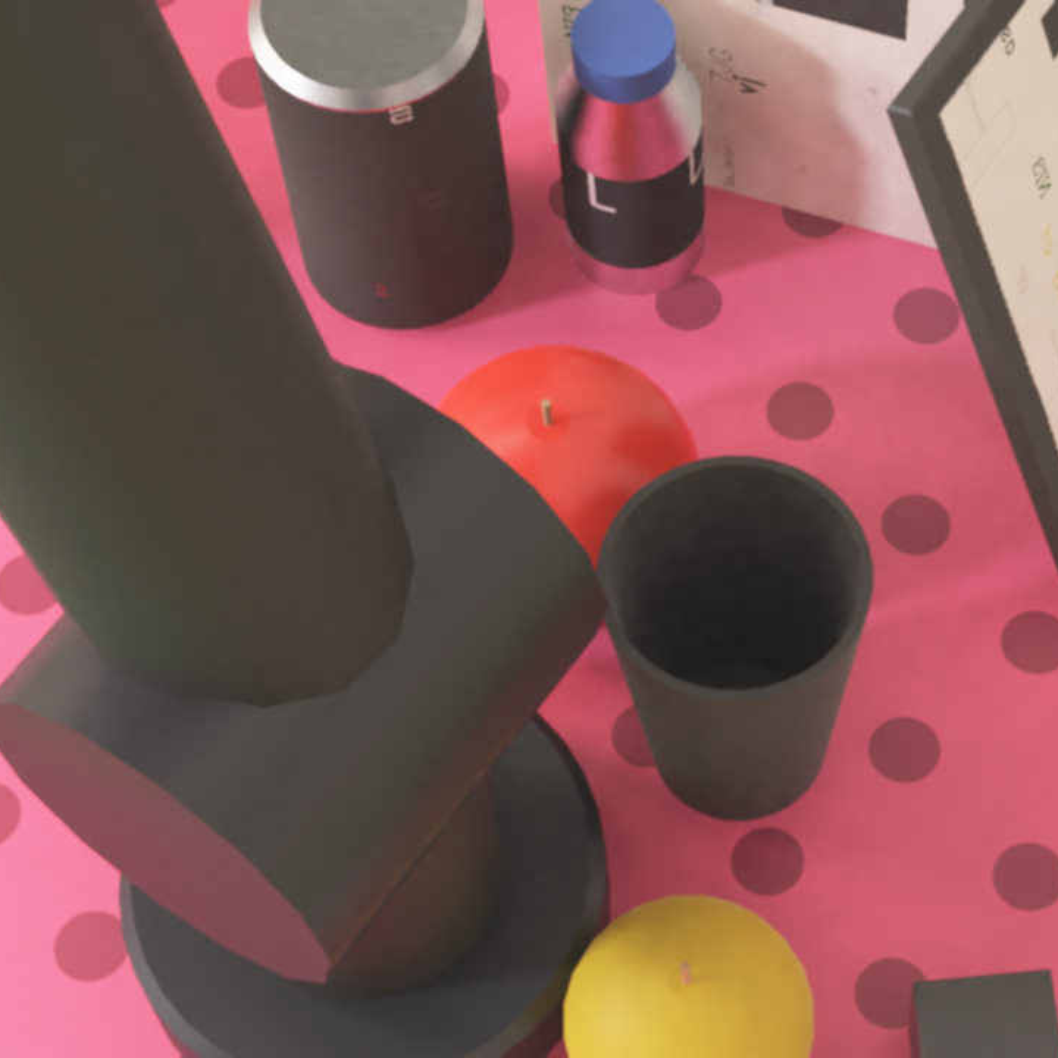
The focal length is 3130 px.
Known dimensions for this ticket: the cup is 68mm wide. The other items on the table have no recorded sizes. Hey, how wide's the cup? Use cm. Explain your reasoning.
True span ≈ 6.8 cm (as stated)
So the width is 6.8 cm.
